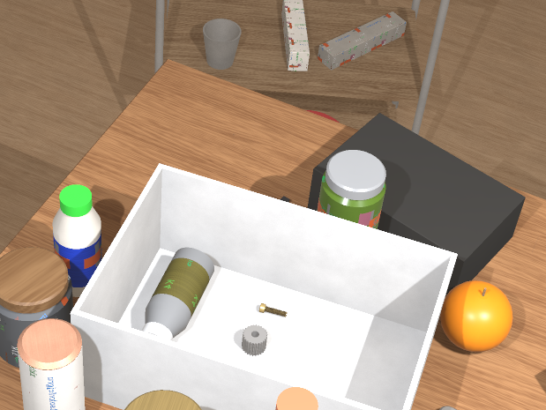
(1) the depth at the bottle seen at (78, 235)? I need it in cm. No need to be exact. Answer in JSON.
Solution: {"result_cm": 116}
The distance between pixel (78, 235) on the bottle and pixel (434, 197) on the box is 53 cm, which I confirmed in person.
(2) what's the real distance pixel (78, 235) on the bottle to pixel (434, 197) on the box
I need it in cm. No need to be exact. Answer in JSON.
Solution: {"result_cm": 53}
